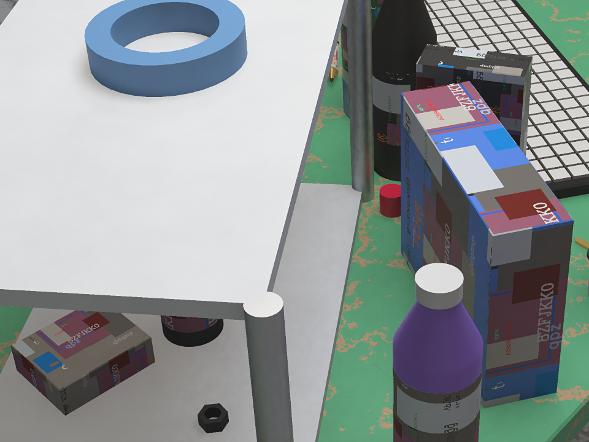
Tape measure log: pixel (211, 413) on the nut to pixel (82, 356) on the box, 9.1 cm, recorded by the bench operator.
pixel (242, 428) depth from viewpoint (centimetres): 74.7
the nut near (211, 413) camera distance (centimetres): 75.4
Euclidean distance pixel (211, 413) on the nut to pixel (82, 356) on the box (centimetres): 9.1
